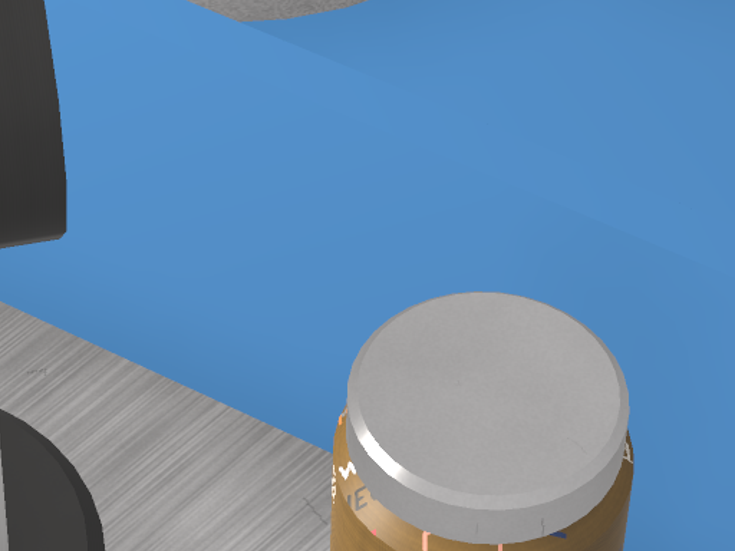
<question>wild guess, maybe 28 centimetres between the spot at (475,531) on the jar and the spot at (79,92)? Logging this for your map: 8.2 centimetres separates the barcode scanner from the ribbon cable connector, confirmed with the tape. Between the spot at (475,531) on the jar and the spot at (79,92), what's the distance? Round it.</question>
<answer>The Euclidean distance from the spot at (475,531) on the jar to the spot at (79,92) measures 18 centimetres.</answer>
